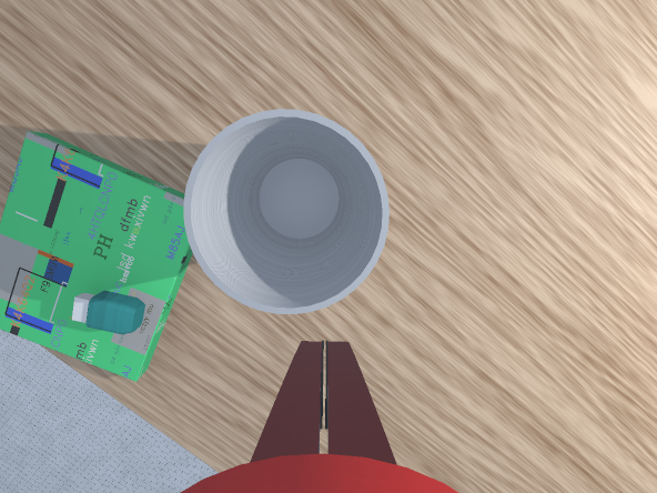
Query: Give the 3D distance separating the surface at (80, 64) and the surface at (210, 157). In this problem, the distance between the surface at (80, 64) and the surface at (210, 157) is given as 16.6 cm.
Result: I get 16.6 cm.
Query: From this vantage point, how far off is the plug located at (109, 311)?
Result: Depth: 24.3 cm.
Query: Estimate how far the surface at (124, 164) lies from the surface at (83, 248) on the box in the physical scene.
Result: 6.2 cm
